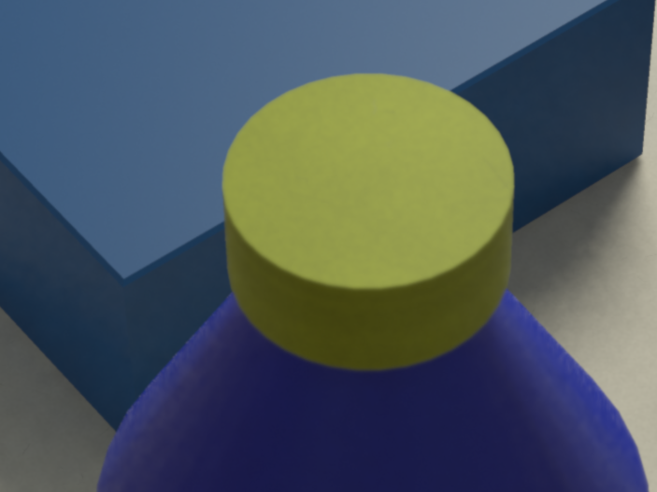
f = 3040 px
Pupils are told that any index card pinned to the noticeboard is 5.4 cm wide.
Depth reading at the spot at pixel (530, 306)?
54.4 cm
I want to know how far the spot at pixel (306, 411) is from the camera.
32.2 cm
